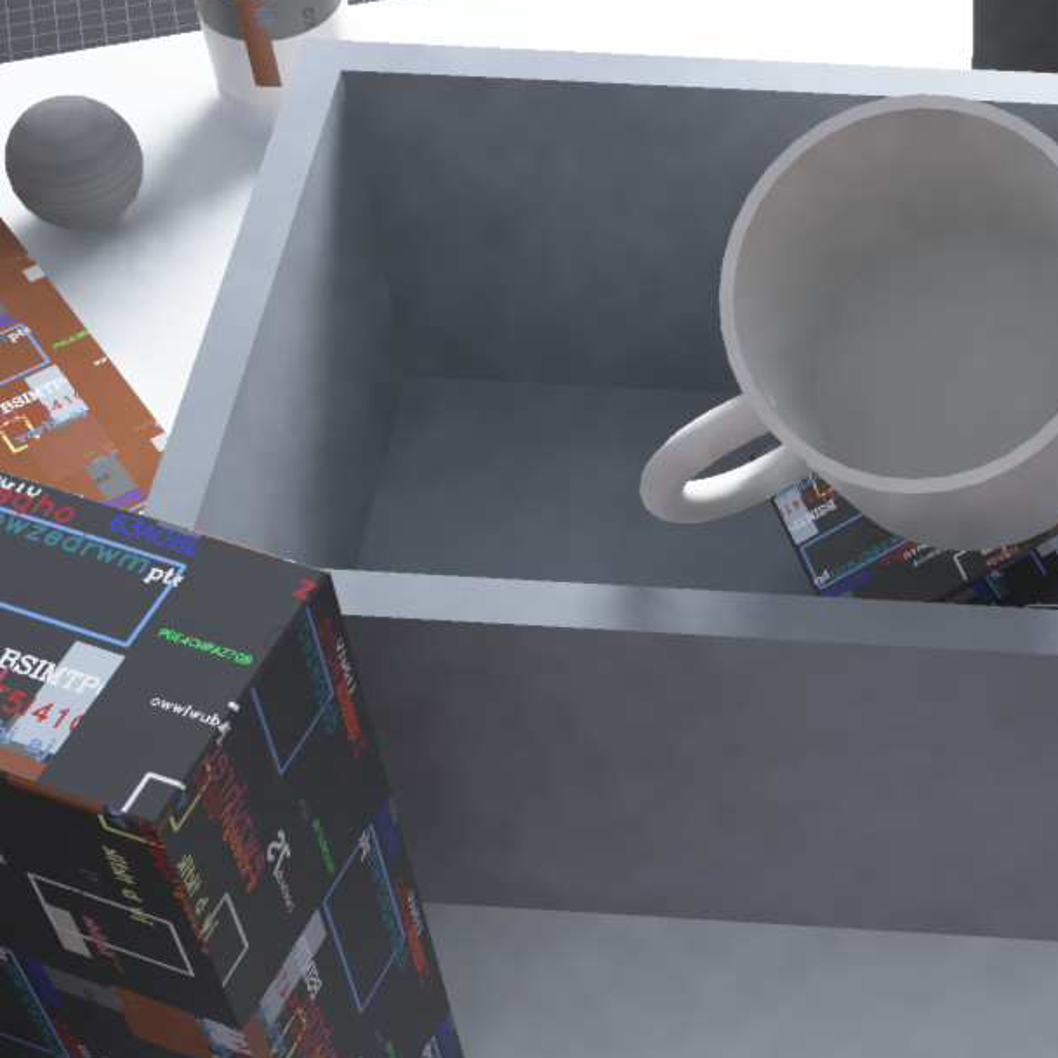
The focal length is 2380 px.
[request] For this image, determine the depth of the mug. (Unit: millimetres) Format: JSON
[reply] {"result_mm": 608}
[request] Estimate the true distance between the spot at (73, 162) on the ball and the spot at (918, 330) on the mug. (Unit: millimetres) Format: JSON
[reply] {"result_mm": 308}
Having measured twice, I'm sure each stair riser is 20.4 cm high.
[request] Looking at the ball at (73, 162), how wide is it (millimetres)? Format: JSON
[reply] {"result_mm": 42}
